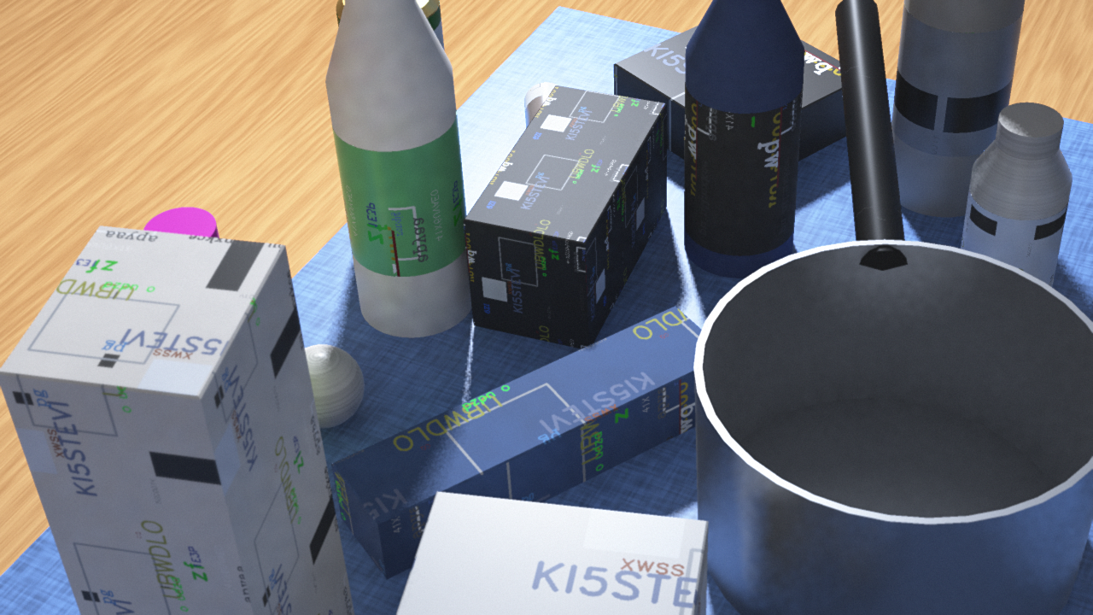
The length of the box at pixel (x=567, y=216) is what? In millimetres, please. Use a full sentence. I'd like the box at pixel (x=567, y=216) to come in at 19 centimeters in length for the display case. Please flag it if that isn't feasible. Along its longest axis, the box at pixel (x=567, y=216) measures 144 mm.
